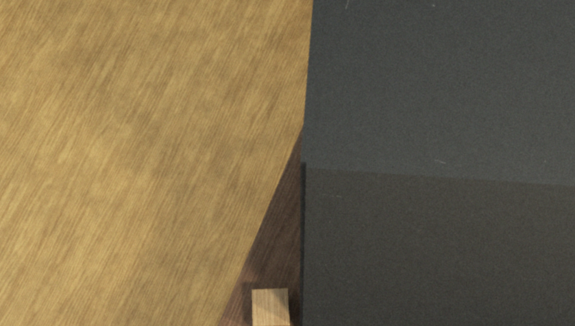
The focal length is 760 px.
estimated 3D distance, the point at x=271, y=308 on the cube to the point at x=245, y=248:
772 millimetres.
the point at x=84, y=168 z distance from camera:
1850 millimetres.
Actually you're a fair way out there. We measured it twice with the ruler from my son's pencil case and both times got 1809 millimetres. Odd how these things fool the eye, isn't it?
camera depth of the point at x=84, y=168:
1809 millimetres.
